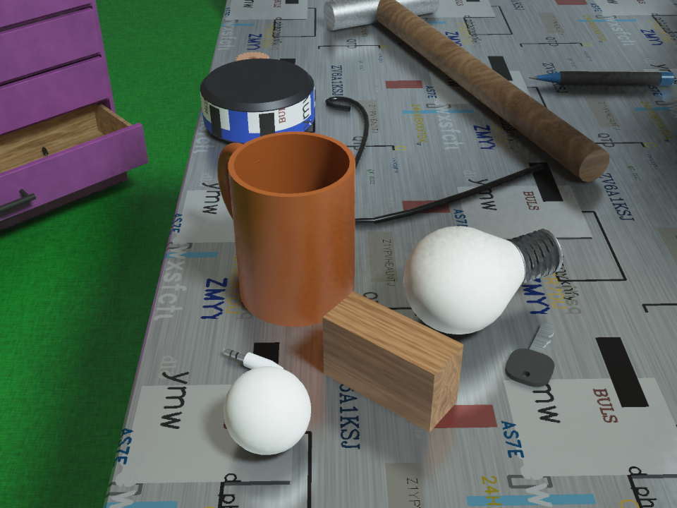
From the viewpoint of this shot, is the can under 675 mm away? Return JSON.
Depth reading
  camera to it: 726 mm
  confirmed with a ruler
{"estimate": false}
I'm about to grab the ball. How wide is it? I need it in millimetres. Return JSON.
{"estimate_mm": 46}
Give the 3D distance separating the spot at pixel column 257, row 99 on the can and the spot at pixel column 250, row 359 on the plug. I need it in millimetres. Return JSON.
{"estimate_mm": 286}
